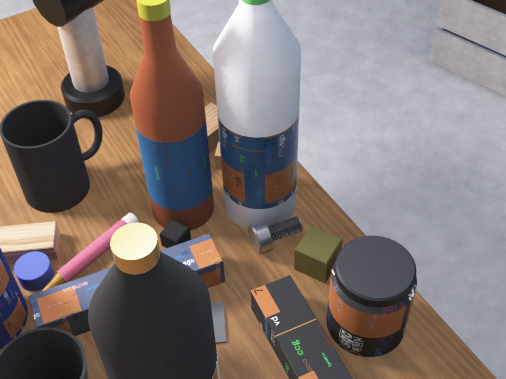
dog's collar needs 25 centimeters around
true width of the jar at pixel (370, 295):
8 centimeters.
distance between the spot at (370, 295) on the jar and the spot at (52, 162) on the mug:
39.6 centimeters.
